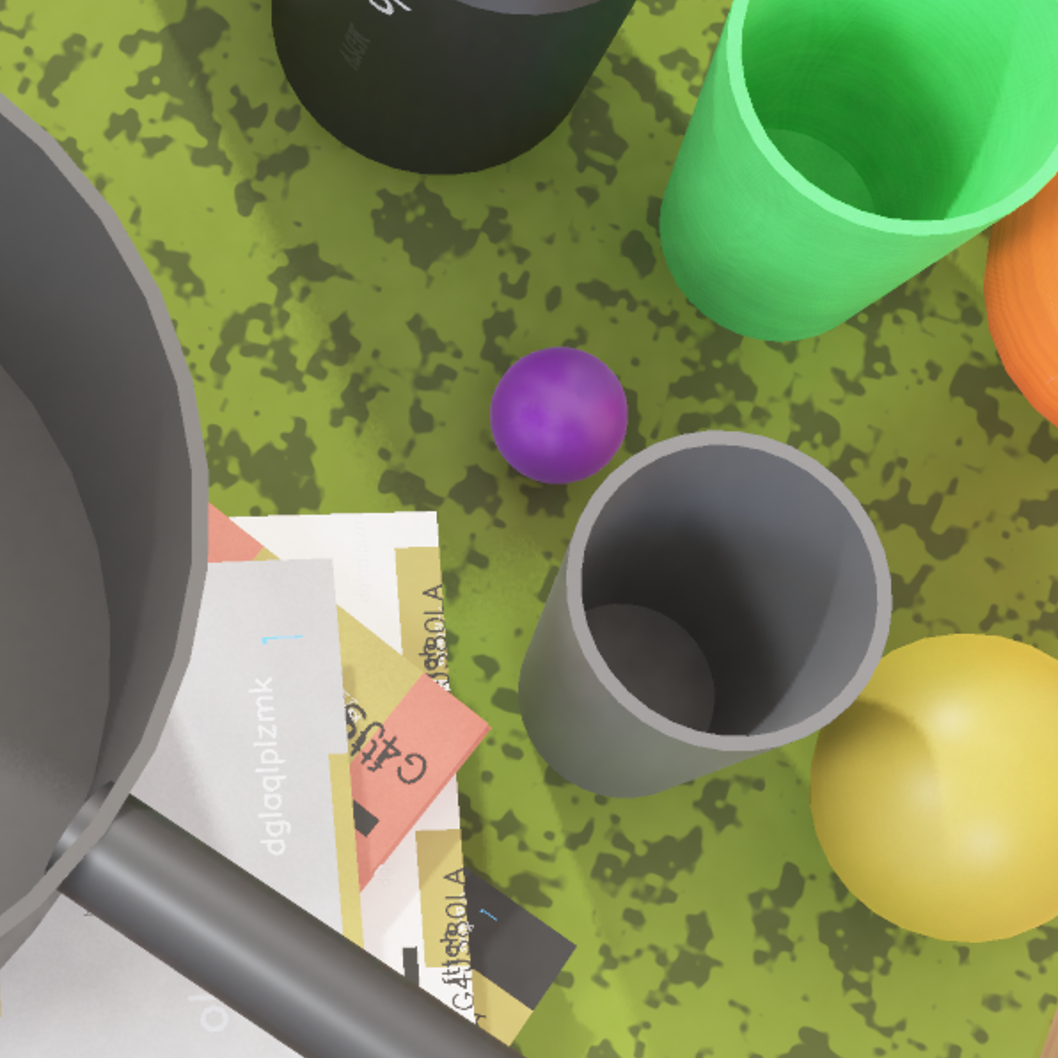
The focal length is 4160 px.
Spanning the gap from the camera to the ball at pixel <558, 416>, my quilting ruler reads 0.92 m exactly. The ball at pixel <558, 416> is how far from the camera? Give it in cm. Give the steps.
Depth = 92.0 cm (from the question)
No estimate is needed, so the answer is 92.0 cm.
